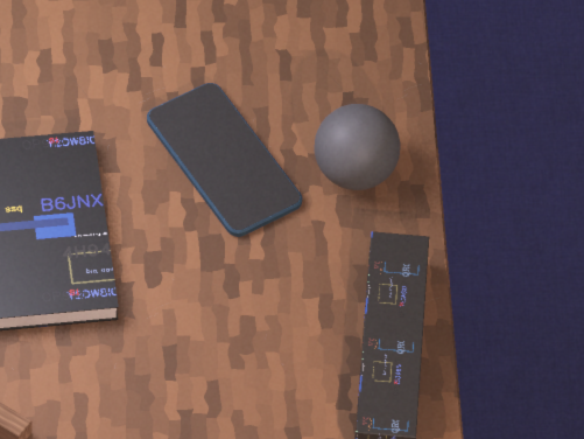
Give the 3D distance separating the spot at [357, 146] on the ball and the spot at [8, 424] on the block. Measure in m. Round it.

0.4 m

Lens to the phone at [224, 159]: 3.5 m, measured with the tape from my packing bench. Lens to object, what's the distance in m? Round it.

3.5 m

